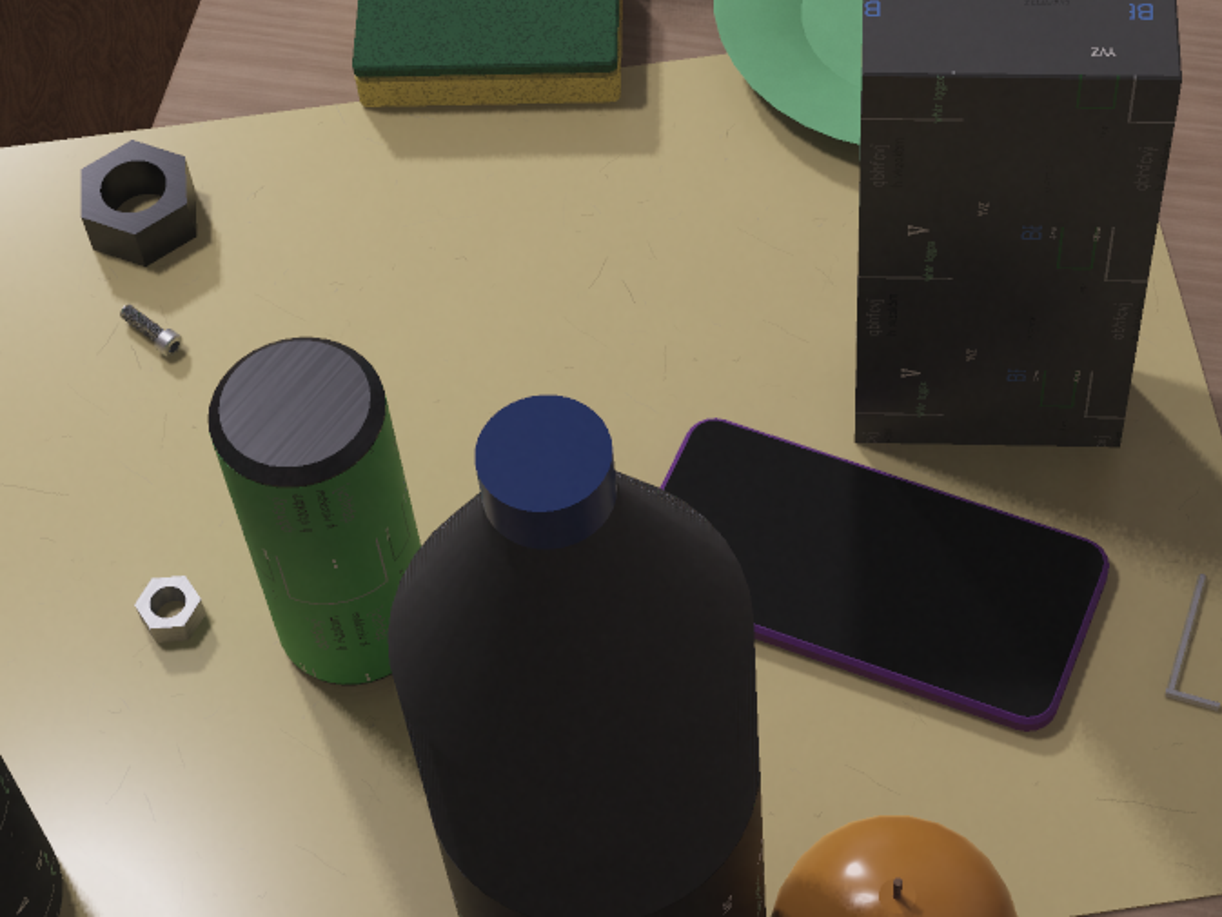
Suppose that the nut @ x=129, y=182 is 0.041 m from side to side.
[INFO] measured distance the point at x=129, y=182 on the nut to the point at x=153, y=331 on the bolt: 0.068 m.
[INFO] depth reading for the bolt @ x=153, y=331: 0.992 m.
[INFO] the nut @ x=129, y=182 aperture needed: 0.041 m.
